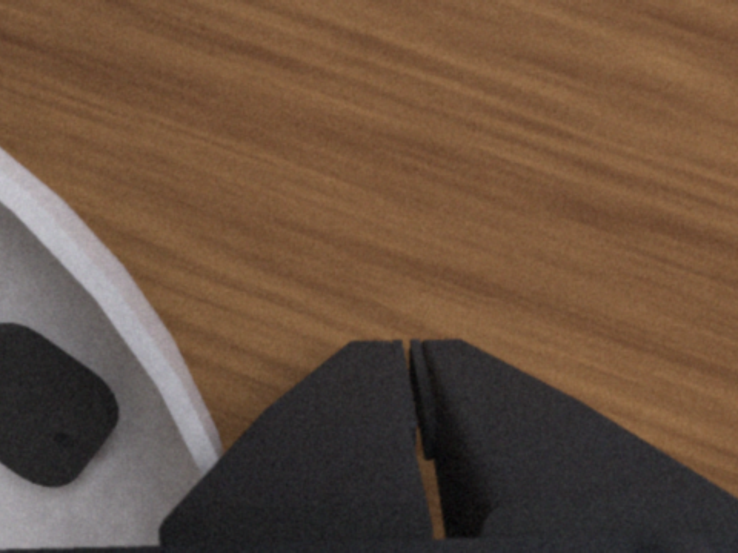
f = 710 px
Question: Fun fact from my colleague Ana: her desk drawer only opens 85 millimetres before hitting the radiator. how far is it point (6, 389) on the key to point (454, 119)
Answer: About 86 millimetres.

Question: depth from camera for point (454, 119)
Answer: 94 millimetres.

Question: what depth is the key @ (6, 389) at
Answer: Somewhere near 118 millimetres.

